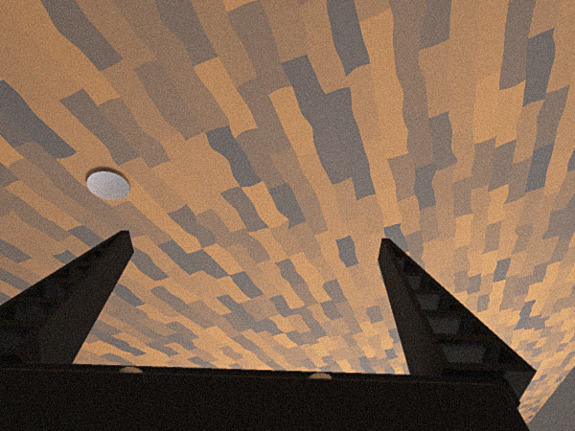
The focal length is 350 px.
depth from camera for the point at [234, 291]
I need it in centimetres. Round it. 30 centimeters.
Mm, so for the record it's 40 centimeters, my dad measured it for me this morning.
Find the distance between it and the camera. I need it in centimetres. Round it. 40 centimeters.
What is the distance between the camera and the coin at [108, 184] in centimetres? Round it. 26 centimeters.
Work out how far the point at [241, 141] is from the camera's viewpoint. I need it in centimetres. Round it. 25 centimeters.
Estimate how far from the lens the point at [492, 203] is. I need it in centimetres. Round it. 34 centimeters.
